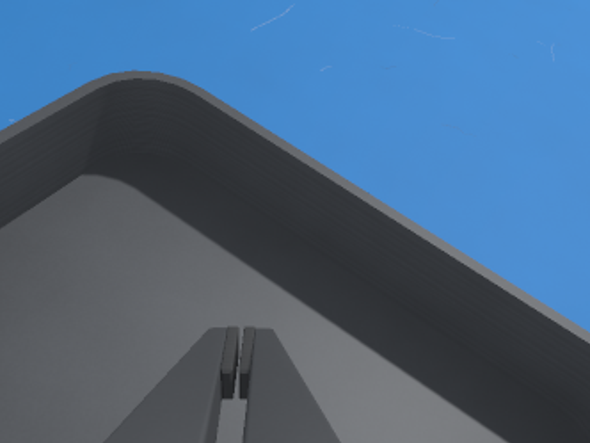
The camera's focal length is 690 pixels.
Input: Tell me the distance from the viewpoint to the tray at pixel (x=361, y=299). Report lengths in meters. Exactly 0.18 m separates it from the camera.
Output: 0.18 m
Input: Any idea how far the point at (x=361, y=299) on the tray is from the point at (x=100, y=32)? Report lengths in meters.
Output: 0.131 m
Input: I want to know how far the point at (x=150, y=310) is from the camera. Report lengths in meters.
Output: 0.164 m
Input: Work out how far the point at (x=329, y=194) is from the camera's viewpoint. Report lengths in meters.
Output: 0.173 m
